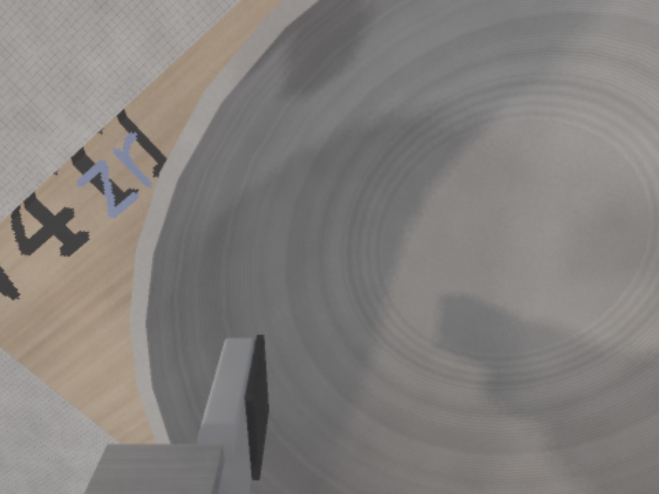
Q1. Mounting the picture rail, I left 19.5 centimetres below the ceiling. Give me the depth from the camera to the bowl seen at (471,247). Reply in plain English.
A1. The distance between the lens and the bowl seen at (471,247) is 16.2 centimetres.

